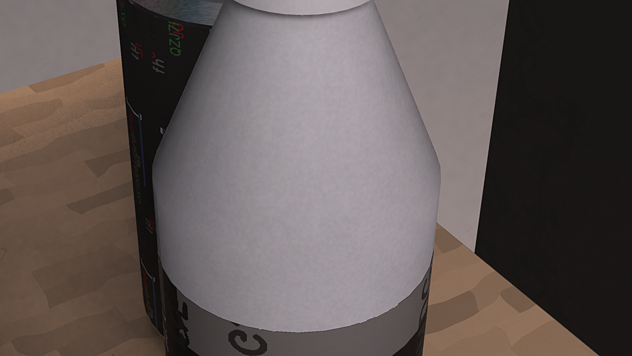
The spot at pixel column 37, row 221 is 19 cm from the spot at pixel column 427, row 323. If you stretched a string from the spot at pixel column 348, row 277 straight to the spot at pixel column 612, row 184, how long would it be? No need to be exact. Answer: 60 cm
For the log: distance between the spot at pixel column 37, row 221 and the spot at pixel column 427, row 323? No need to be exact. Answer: 19 cm
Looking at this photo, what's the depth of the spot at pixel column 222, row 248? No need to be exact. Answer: 27 cm
